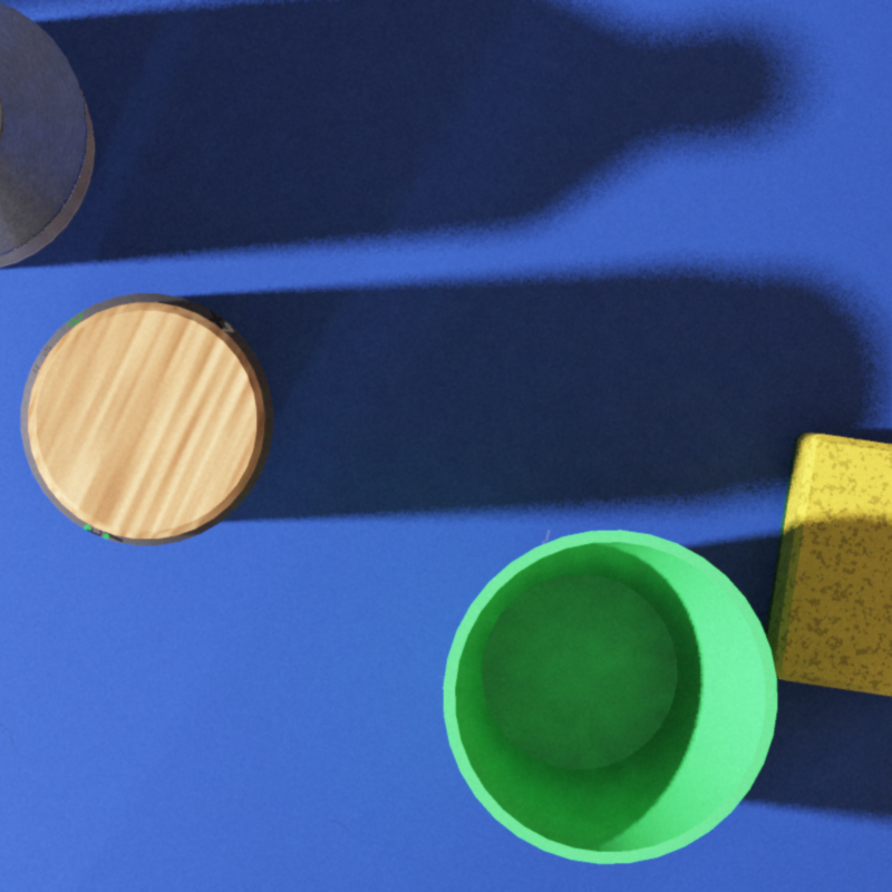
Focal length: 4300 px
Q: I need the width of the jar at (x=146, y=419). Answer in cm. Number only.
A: 6.2
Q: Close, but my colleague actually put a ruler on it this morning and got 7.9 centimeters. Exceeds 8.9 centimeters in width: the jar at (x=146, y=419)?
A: no
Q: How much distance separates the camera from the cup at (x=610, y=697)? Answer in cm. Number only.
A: 153.8
